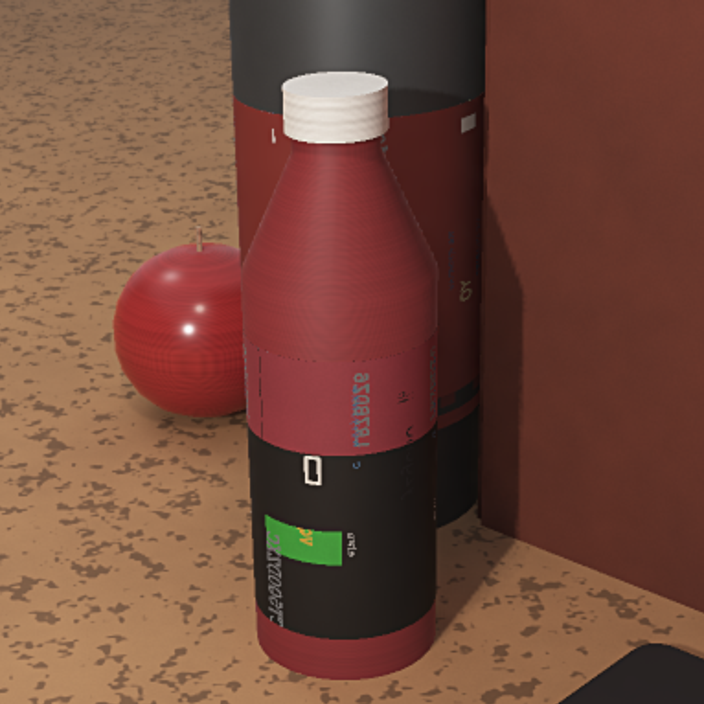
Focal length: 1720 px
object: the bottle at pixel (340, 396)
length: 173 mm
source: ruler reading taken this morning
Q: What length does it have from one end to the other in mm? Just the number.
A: 173
